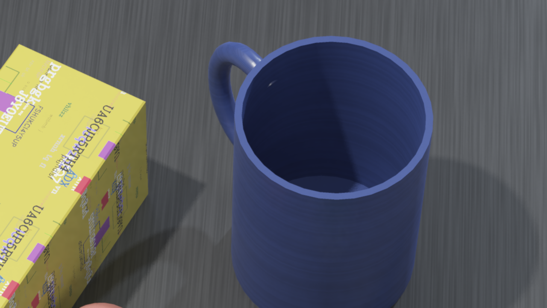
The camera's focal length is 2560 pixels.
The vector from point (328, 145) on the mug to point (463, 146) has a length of 73mm.
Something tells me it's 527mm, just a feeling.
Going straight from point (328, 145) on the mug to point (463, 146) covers 73mm.
